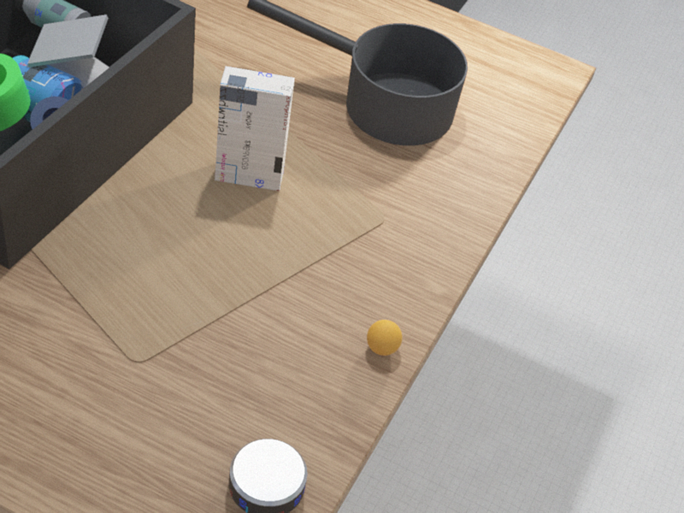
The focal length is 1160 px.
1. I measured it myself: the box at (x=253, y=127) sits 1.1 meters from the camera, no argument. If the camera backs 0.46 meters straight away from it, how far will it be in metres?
1.56 meters
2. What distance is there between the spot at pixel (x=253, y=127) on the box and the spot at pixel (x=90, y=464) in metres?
0.36 meters
